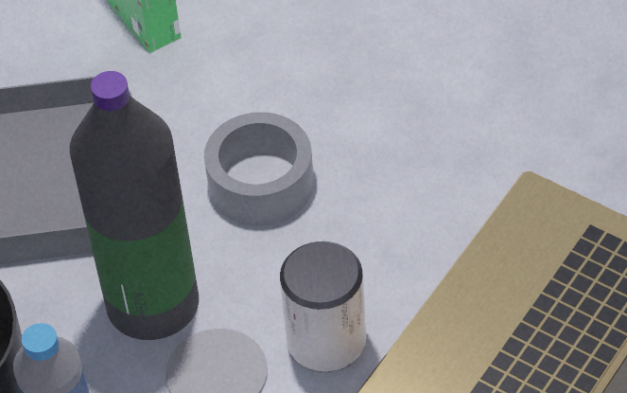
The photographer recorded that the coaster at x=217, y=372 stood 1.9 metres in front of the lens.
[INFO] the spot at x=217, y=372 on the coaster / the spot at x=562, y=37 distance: 0.54 metres
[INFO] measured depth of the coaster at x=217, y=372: 1.9 metres
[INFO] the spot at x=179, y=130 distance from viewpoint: 2.09 metres
